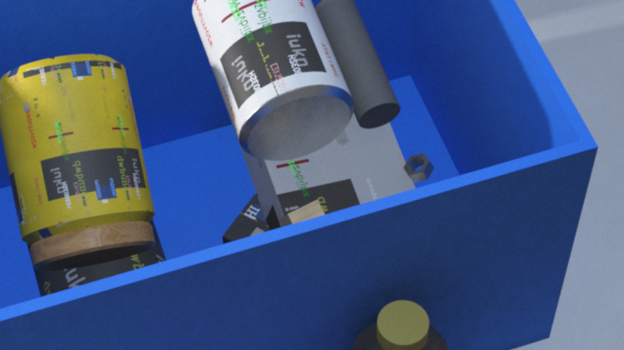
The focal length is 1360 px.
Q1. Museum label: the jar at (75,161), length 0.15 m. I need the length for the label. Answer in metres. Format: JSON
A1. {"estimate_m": 0.15}

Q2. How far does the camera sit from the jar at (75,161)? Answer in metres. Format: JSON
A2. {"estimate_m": 0.927}

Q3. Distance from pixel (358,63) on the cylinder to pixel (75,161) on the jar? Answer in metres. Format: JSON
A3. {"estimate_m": 0.229}

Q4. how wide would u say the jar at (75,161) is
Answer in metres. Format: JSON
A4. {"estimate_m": 0.093}

